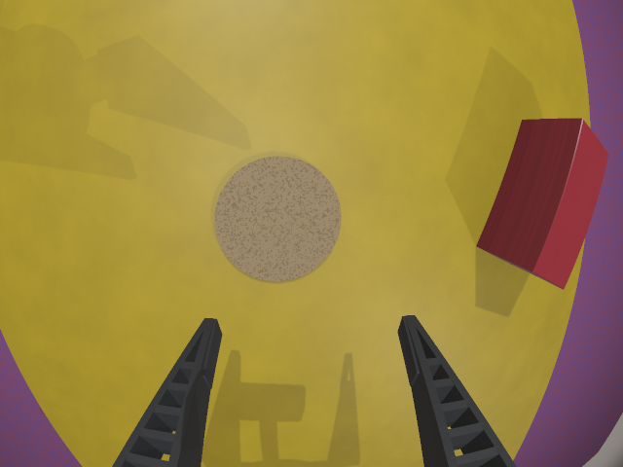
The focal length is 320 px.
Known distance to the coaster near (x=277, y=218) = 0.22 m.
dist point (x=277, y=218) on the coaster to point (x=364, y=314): 0.109 m
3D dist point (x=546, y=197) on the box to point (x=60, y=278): 0.387 m
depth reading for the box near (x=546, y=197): 0.201 m
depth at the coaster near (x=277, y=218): 0.22 m
